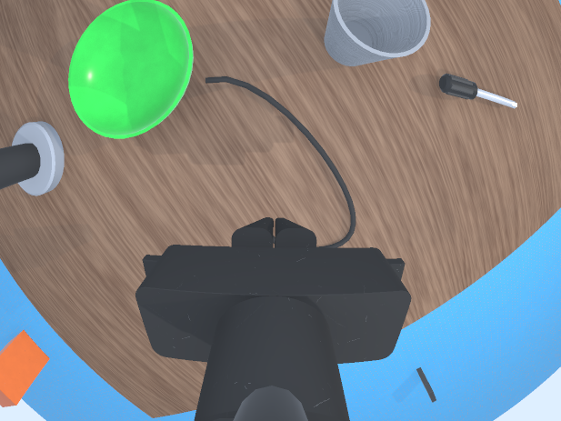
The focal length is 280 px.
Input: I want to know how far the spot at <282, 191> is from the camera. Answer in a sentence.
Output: The distance from the camera to the spot at <282, 191> is 278 millimetres.
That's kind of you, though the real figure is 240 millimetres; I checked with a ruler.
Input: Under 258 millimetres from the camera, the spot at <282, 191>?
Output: yep
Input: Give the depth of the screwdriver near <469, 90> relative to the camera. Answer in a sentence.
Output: The camera sees the screwdriver near <469, 90> at a depth of 196 millimetres.
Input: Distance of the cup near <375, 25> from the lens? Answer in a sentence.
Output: The cup near <375, 25> sits 180 millimetres from the camera.
